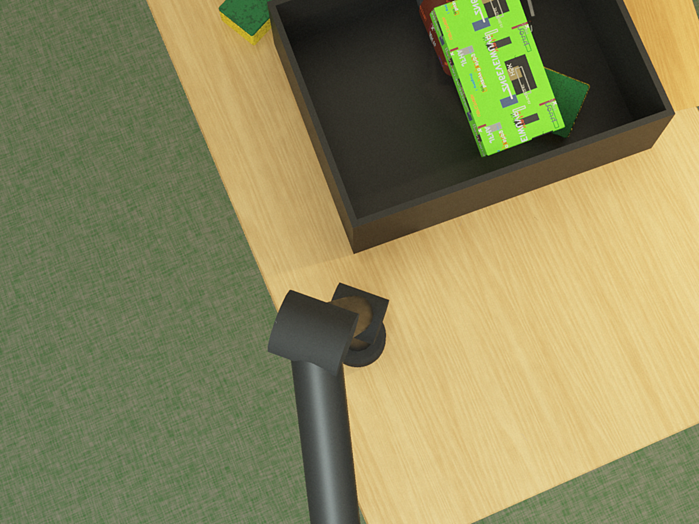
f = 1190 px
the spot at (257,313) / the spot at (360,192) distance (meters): 0.66
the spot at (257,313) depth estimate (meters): 2.1
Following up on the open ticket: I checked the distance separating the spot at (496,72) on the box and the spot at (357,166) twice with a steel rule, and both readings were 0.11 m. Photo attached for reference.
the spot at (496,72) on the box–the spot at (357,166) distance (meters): 0.11
